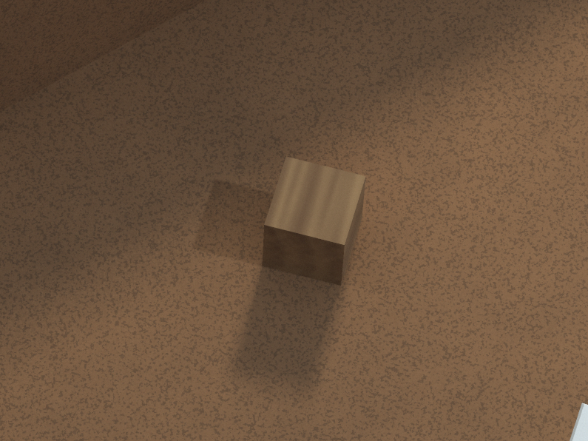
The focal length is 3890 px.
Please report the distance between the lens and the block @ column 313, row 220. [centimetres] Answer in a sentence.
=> The distance from the camera to the block @ column 313, row 220 is 118.8 cm.
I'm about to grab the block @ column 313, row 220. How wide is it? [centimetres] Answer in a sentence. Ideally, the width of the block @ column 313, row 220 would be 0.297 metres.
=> The width across the block @ column 313, row 220 works out to 2.8 cm.
